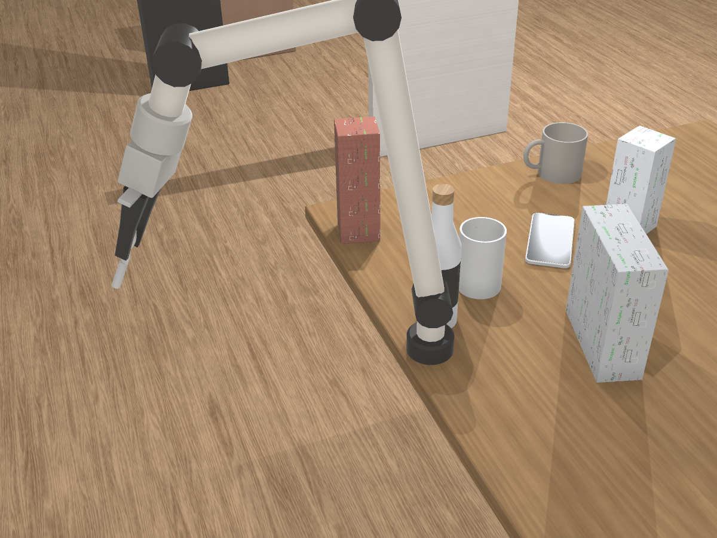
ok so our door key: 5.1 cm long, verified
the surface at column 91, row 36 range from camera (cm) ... 410.3
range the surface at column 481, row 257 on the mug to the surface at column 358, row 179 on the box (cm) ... 25.4
